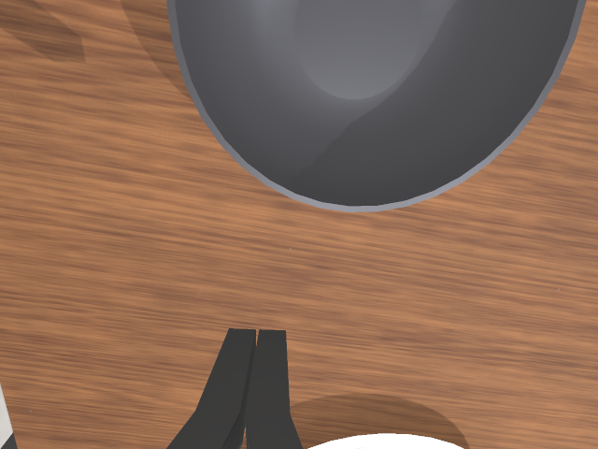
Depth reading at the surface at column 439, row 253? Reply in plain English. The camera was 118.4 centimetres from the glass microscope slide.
About 21.7 centimetres from the camera.
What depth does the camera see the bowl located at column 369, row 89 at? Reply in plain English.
The depth is 17.2 centimetres.
